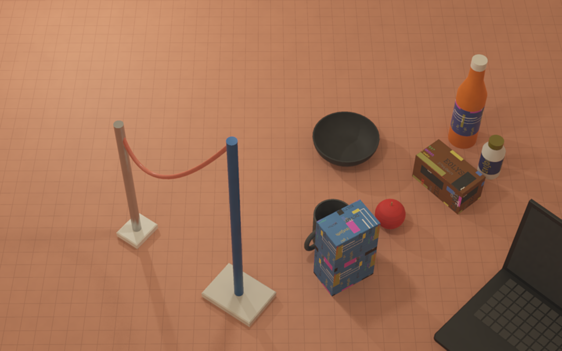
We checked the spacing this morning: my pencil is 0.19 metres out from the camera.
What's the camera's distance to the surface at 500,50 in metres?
Approximately 2.3 meters.
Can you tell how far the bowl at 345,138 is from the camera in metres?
Approximately 2.13 meters.
